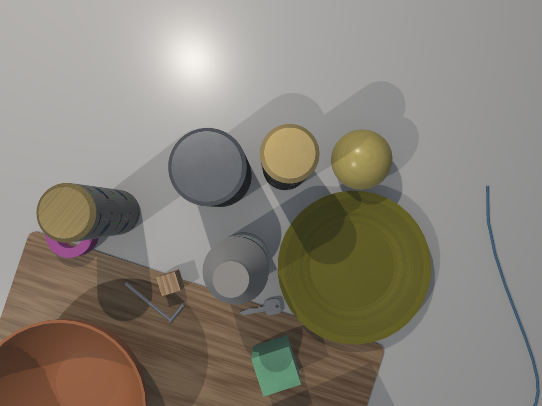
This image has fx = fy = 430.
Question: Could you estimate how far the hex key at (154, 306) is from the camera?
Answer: It's 501 millimeters away.

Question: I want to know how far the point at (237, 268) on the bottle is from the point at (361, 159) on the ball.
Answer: I'd say 182 millimeters.

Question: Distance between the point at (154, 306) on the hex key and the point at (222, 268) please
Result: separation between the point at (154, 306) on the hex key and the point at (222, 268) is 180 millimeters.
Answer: From what you told me, 180 millimeters.

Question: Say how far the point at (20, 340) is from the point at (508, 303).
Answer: It comes to 520 millimeters.

